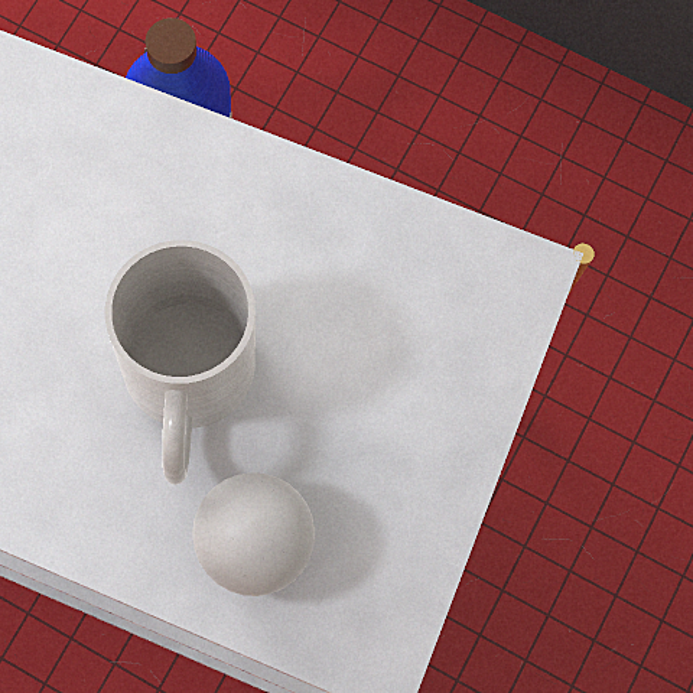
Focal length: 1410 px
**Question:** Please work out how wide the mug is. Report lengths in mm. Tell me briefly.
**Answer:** Around 64 mm across.

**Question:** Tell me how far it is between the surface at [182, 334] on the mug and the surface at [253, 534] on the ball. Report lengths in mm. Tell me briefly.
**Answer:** It comes to 126 mm.

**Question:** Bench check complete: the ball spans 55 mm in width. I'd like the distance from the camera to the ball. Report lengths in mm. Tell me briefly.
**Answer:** It's 623 mm away.

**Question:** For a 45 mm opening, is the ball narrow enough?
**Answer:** No.

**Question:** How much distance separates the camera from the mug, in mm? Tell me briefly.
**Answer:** The depth is 703 mm.

